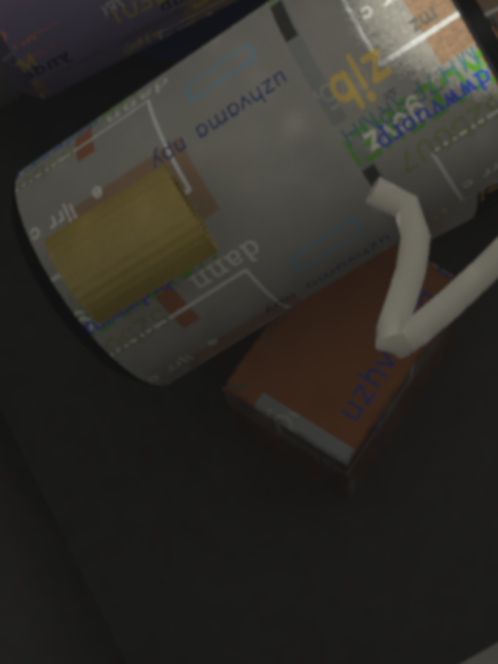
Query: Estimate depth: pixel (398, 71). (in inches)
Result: 10.6 inches
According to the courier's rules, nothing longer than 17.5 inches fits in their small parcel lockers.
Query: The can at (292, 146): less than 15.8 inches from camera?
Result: Yes
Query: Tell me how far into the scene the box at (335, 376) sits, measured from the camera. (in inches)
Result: 12.9 inches
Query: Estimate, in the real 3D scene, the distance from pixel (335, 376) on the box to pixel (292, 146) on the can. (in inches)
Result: 3 inches
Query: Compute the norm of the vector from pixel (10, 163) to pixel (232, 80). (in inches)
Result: 6 inches
